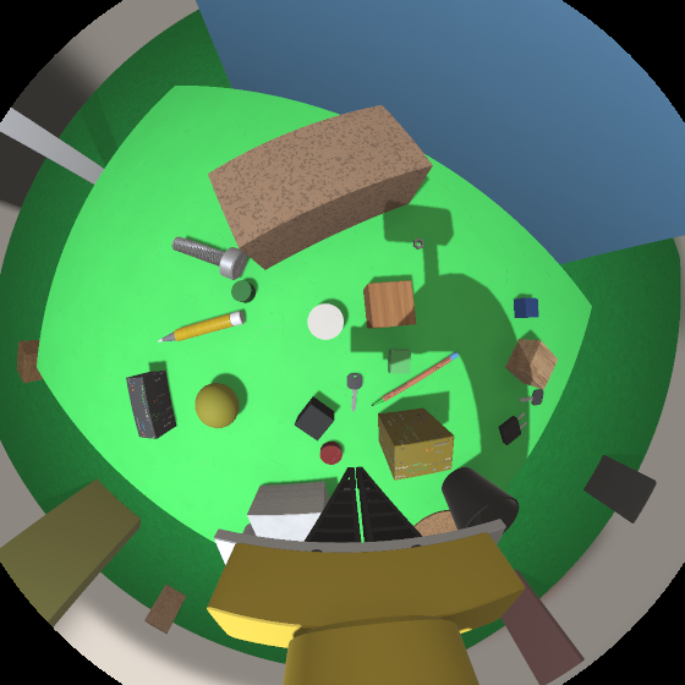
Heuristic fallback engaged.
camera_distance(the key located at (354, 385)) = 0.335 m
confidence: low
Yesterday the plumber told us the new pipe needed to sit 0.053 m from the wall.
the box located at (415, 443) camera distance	0.221 m
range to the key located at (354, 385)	0.309 m
